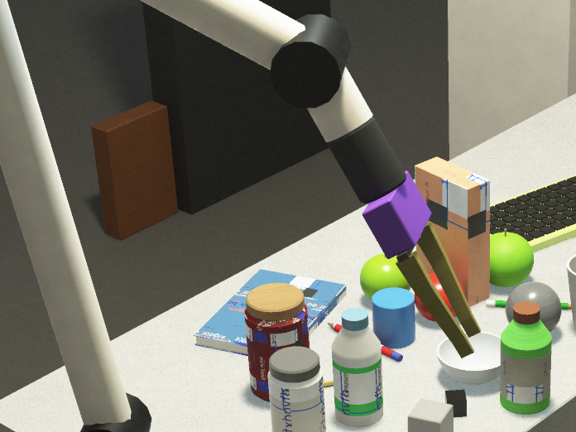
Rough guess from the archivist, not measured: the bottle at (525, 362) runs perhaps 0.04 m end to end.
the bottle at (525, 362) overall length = 0.13 m
